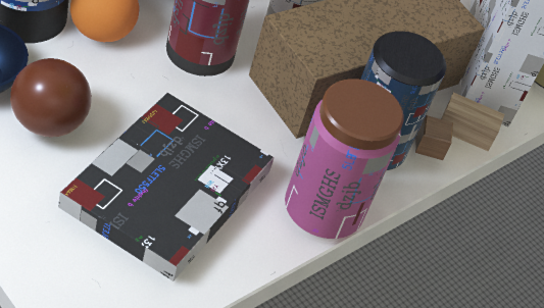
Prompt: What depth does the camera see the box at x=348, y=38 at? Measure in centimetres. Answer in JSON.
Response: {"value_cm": 100.4}

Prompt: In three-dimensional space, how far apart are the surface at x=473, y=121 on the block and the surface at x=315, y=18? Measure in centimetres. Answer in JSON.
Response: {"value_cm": 18.1}

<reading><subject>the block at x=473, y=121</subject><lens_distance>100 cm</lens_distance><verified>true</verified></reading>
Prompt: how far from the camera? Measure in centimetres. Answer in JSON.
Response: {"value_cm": 100}

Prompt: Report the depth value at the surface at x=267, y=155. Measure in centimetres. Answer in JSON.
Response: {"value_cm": 92.8}

